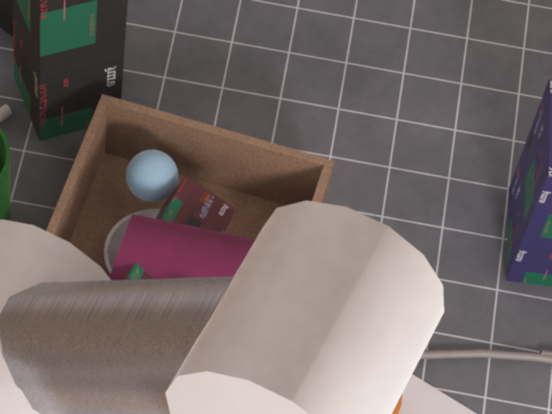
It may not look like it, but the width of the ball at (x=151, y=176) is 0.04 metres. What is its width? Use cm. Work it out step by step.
Real span = 4.0 cm (given)
So the width is 4.0 cm.
